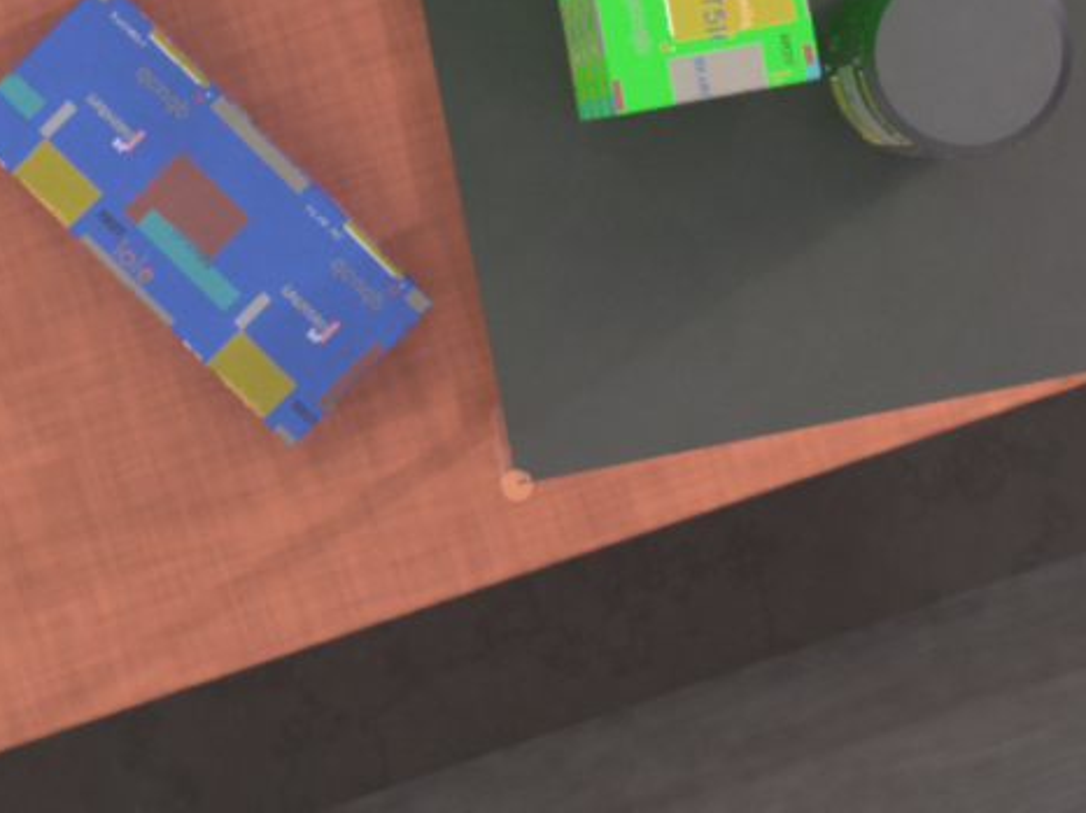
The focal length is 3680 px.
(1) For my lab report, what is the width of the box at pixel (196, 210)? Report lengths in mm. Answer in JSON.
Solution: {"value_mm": 86}
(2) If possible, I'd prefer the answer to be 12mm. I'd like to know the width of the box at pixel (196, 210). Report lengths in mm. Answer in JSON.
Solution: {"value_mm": 86}
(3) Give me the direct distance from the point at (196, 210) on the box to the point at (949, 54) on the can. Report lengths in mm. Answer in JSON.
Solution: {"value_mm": 494}
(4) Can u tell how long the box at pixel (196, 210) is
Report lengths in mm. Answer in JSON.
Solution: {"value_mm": 195}
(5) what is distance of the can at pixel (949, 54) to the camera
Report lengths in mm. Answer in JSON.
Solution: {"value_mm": 1138}
